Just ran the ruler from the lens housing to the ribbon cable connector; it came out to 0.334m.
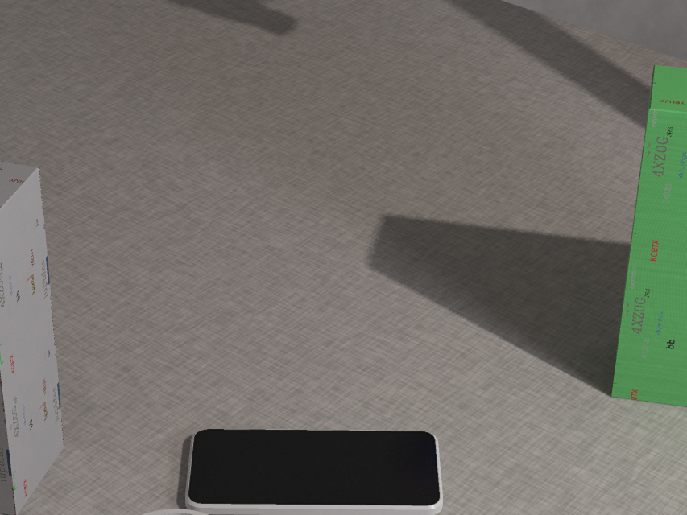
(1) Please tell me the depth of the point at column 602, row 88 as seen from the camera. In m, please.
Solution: Roughly 1.49m
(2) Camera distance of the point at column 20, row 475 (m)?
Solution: Roughly 1.004m
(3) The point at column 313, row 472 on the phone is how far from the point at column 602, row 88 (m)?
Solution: Roughly 0.586m
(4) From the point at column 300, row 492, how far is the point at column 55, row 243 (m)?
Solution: Roughly 0.341m
